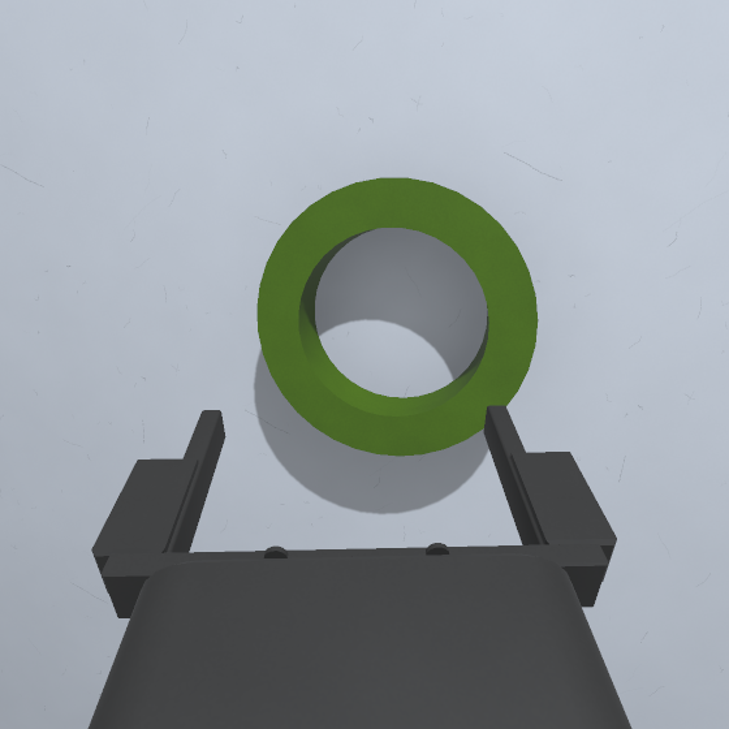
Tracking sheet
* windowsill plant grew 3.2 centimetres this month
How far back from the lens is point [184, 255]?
The distance from the camera to point [184, 255] is 24.9 centimetres.
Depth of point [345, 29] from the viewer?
Point [345, 29] is at a depth of 21.1 centimetres.
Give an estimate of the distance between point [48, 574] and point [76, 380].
Taking depth into account, point [48, 574] and point [76, 380] are 12.7 centimetres apart.
